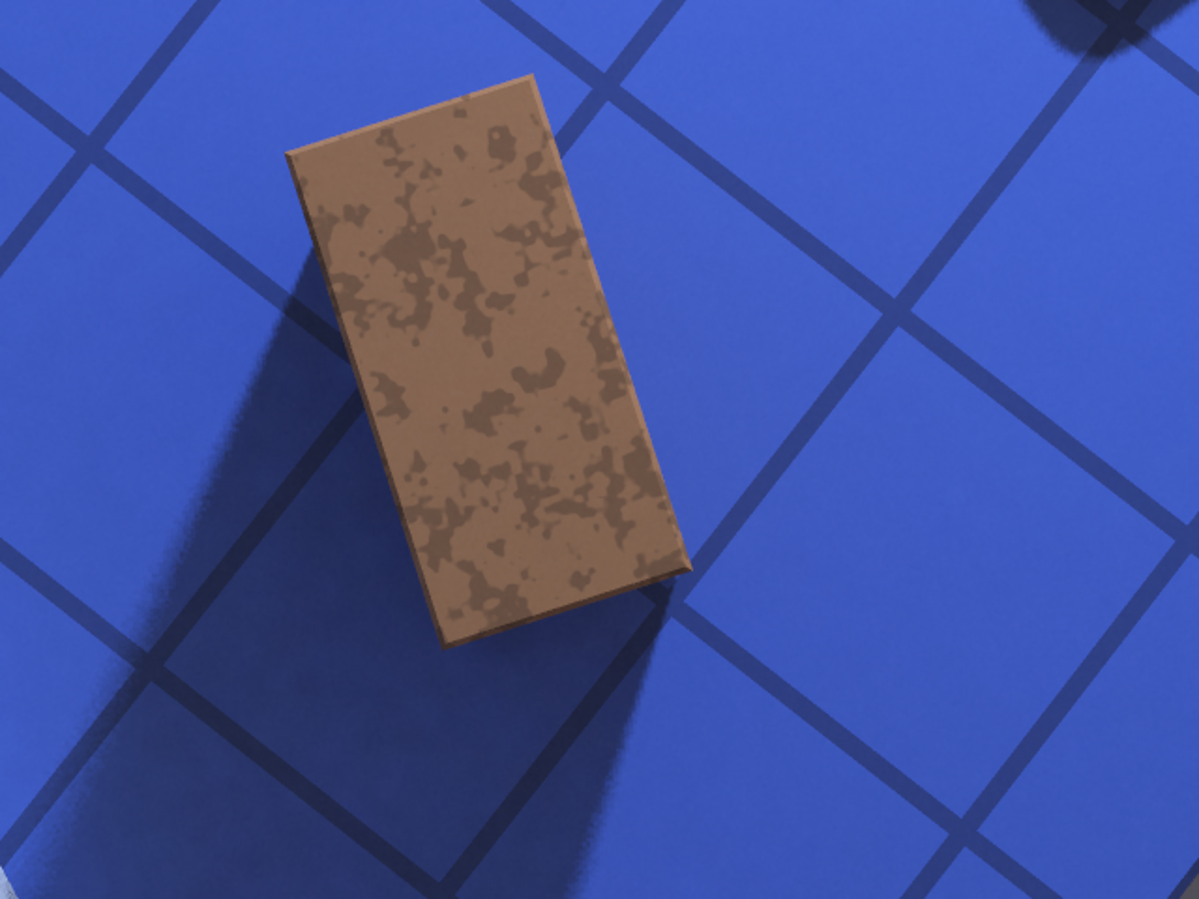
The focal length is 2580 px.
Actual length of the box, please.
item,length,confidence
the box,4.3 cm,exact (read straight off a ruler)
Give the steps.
Actual size ~ 4.3 cm (as stated)
Answer: 4.3 cm
